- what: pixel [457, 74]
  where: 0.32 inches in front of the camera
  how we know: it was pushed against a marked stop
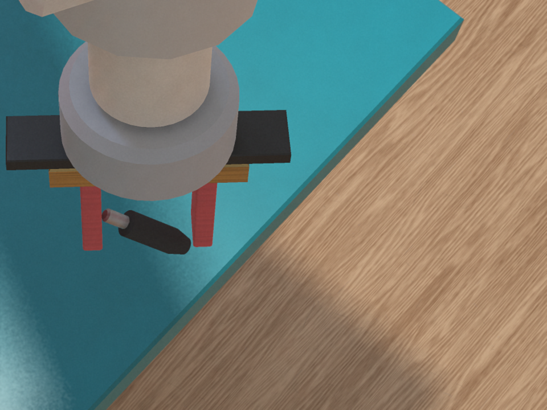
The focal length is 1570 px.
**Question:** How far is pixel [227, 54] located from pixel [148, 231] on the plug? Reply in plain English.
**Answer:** roughly 11.1 inches

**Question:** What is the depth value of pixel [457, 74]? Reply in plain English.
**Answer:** Roughly 65.5 inches. The 0.32 inches figure must have the wrong number or unit.

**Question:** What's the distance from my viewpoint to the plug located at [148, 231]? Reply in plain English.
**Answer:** Around 24.5 inches.

